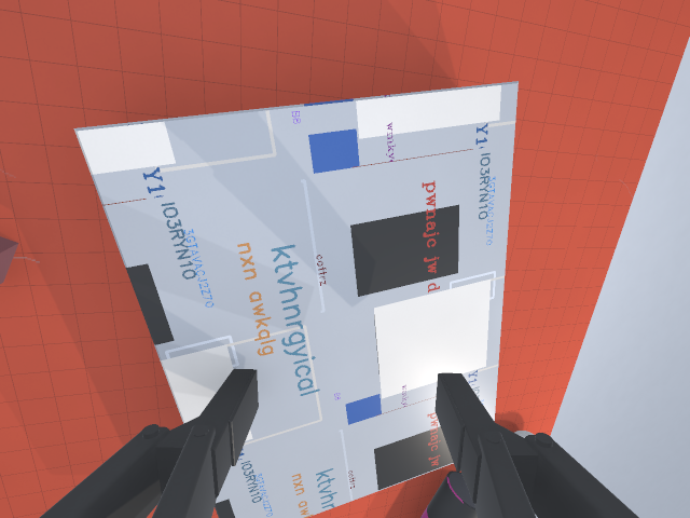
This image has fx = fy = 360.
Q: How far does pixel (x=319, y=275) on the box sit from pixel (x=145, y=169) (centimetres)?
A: 7
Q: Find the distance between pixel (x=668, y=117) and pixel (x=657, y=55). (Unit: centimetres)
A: 115.3
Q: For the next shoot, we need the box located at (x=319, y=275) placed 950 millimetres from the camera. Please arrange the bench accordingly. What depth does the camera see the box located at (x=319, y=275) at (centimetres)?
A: 14.2
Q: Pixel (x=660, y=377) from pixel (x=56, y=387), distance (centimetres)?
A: 199.5
